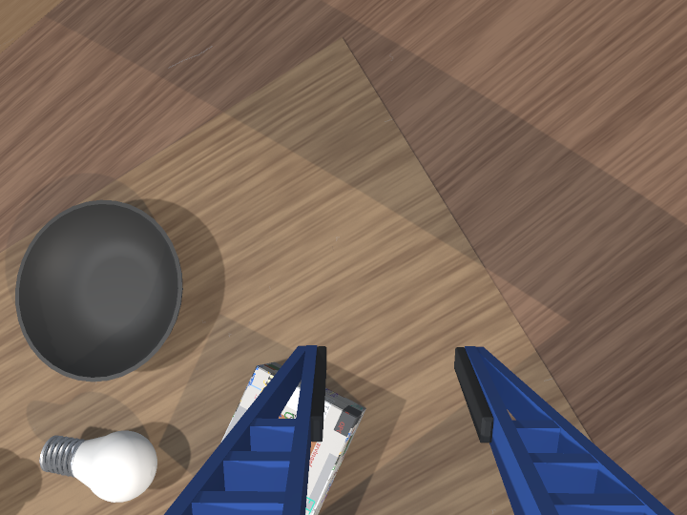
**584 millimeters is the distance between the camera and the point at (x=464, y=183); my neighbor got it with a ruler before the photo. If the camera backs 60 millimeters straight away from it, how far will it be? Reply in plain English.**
Going by the figure you gave, it's 644 millimeters.

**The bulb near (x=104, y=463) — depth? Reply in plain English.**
546 millimeters from the camera.

